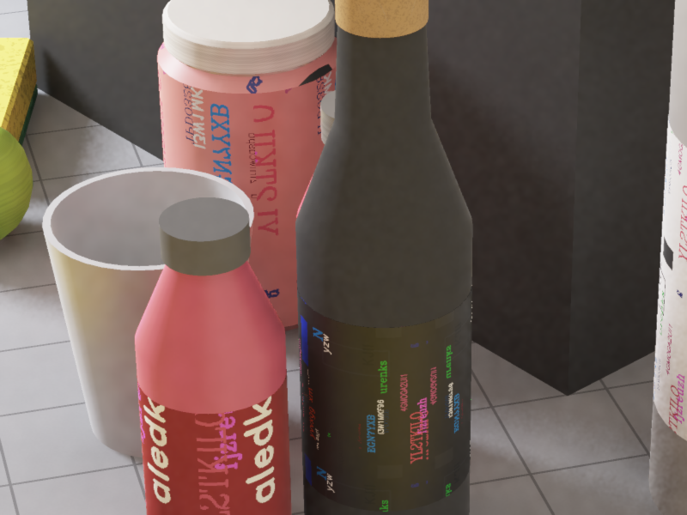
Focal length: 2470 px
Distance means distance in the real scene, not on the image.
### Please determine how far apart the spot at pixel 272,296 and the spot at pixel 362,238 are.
0.216 m

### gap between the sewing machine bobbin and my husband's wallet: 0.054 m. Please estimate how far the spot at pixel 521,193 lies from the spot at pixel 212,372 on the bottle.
0.201 m

